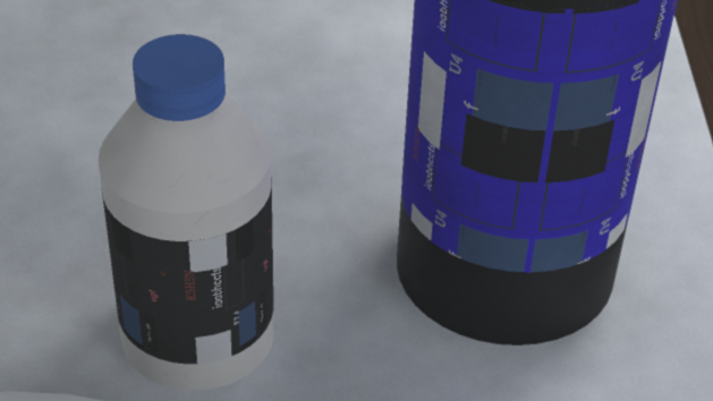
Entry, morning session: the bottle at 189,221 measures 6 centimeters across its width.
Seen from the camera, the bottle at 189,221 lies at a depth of 50.3 centimeters.
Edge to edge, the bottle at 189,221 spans 6 centimeters.
